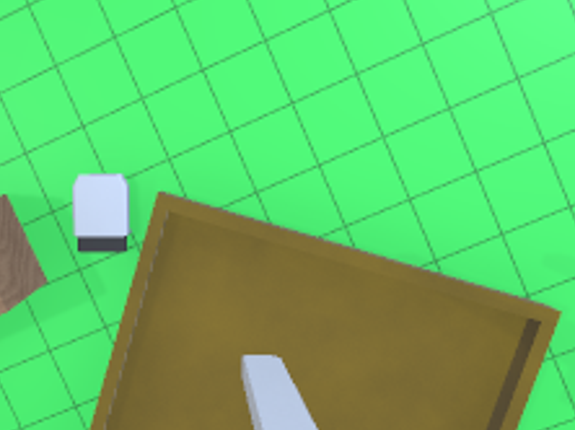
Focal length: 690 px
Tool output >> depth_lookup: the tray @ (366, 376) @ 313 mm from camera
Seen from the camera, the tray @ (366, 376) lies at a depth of 313 mm.
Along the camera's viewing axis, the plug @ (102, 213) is 288 mm out.
